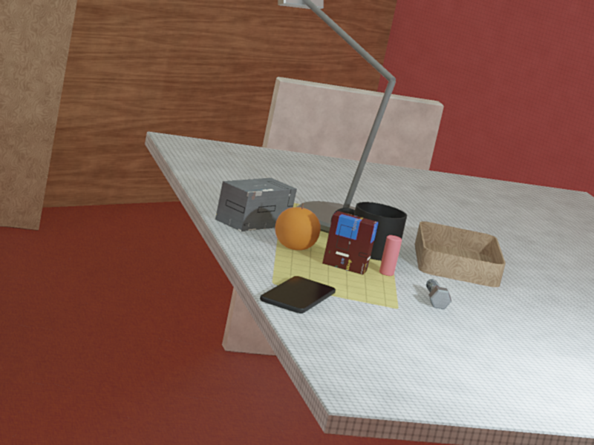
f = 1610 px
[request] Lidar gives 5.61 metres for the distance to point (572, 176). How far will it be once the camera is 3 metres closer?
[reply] 2.61 metres.
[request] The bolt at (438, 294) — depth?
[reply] 2.55 metres.
